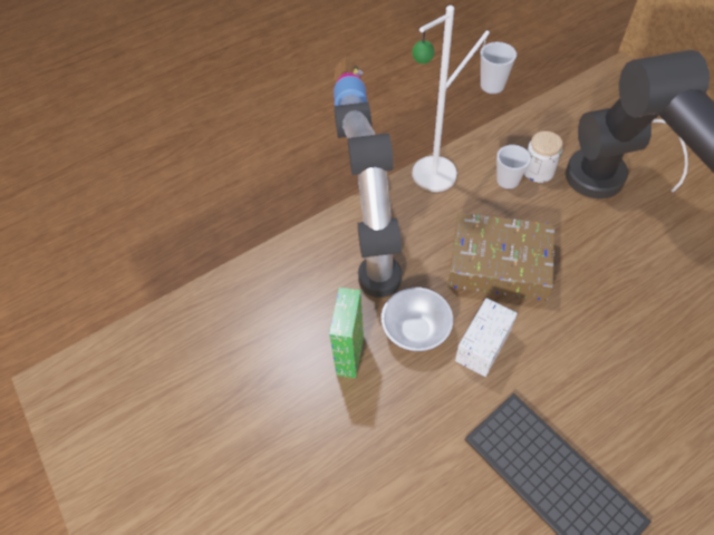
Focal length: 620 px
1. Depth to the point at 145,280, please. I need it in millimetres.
2169 millimetres
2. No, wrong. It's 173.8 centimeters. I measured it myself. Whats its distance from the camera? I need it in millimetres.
1738 millimetres
